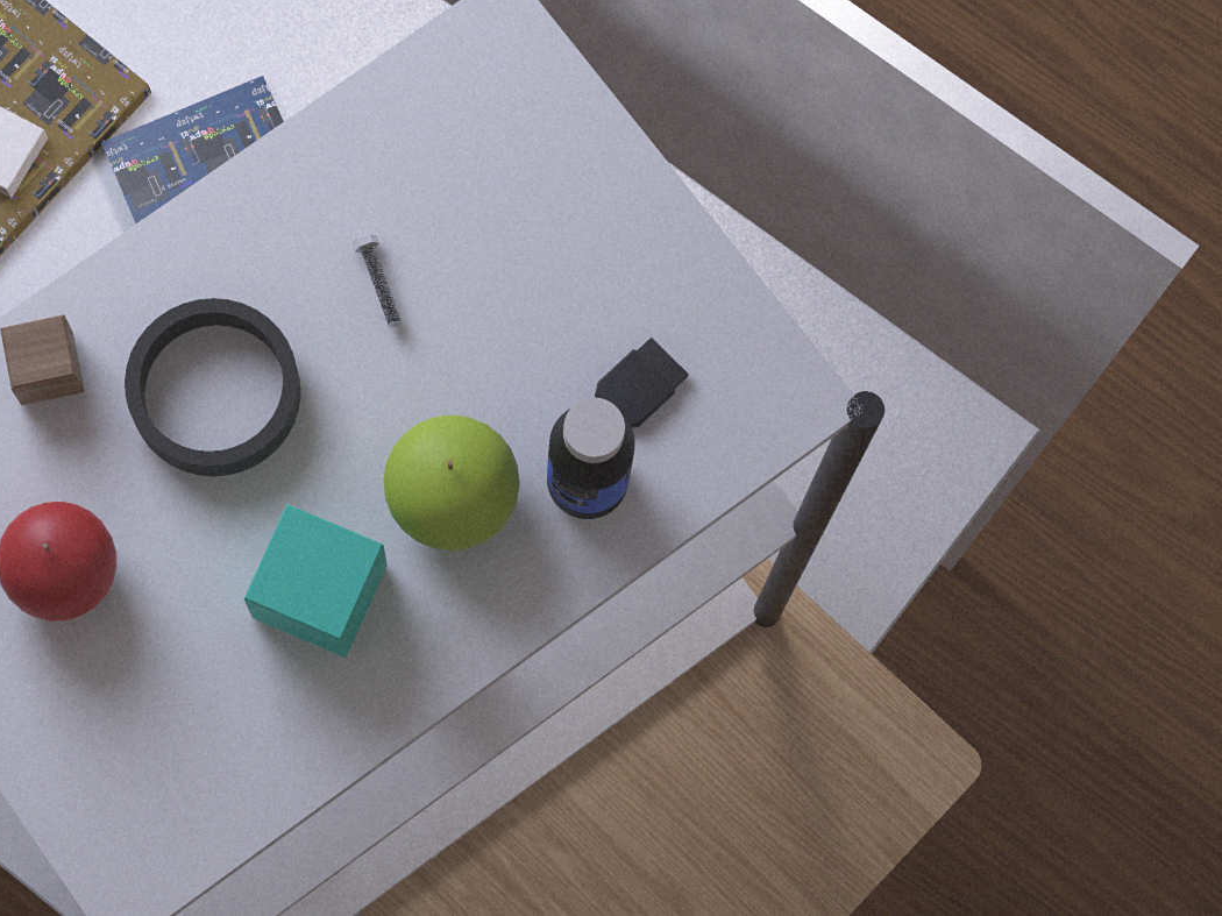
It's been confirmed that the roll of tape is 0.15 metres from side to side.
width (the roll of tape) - 0.15 metres
